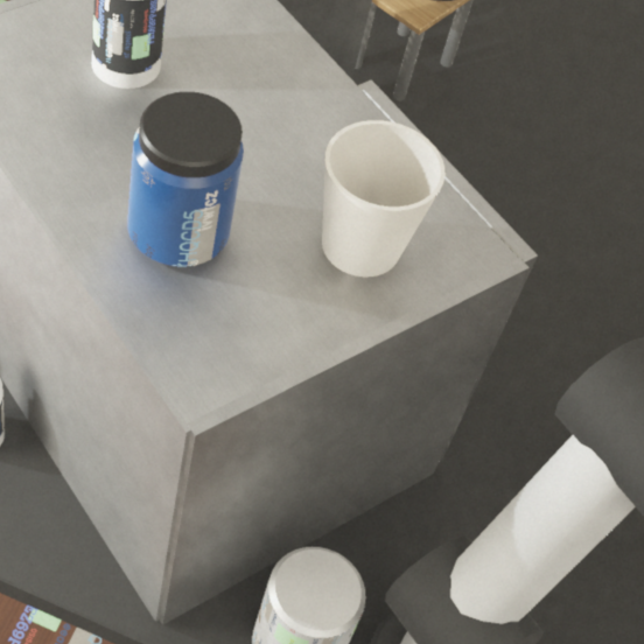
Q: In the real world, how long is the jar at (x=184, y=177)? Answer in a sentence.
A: I make the jar at (x=184, y=177) about 12.1 cm.
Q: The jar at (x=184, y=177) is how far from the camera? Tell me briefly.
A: About 88.4 cm.
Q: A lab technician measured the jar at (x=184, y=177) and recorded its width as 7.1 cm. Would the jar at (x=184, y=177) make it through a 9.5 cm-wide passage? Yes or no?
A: yes
